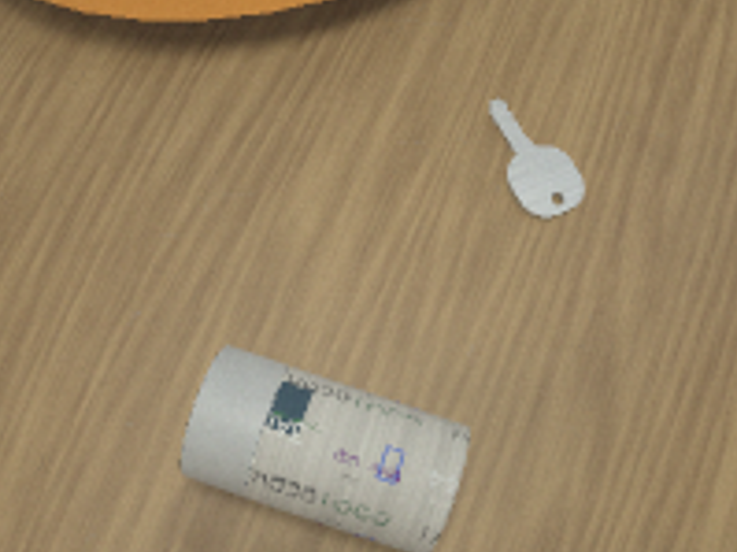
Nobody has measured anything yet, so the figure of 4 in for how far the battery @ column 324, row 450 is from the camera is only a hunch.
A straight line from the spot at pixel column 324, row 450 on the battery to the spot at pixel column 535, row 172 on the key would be 4 in long.
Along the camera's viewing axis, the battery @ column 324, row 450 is 7 in out.
